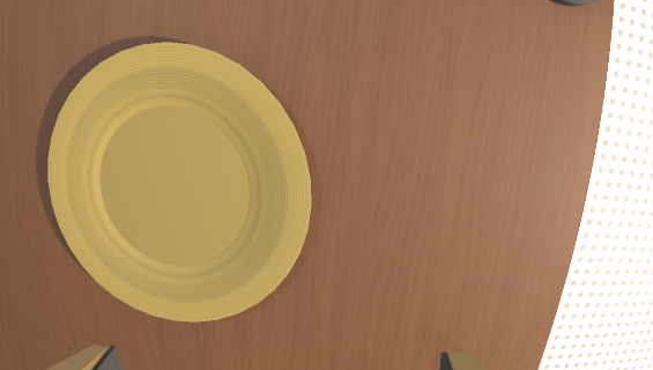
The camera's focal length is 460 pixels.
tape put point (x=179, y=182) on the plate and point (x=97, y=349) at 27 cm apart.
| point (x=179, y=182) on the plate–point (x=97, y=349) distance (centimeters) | 27 |
